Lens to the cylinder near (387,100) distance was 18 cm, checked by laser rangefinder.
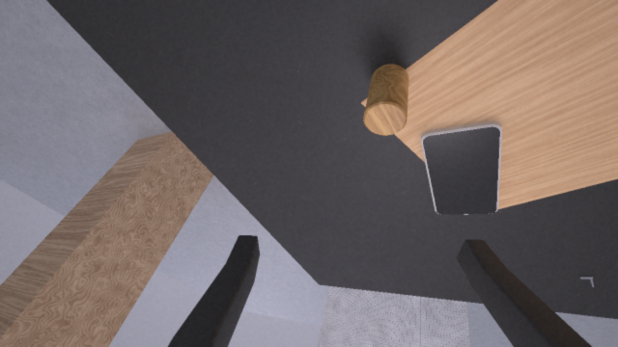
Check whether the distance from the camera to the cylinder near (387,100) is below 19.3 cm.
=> Yes.
